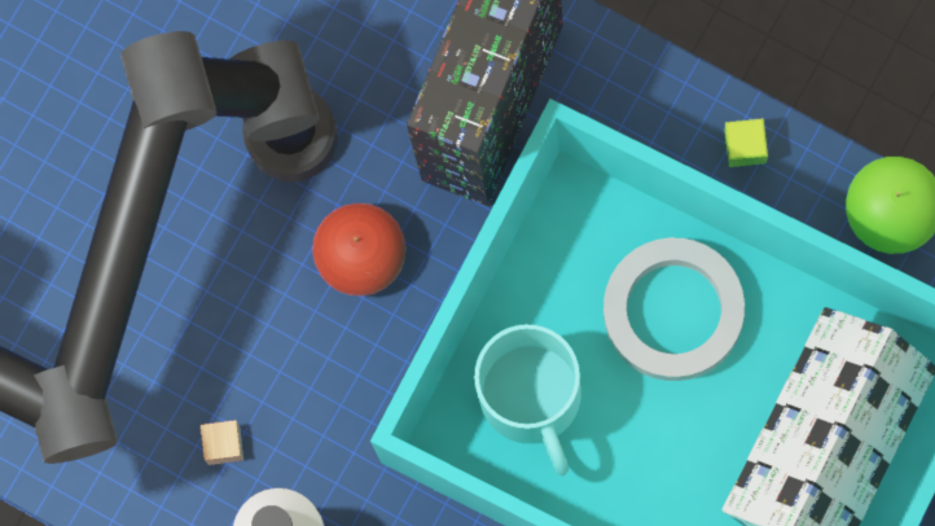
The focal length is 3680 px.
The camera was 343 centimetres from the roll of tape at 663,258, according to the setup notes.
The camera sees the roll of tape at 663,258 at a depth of 343 centimetres.
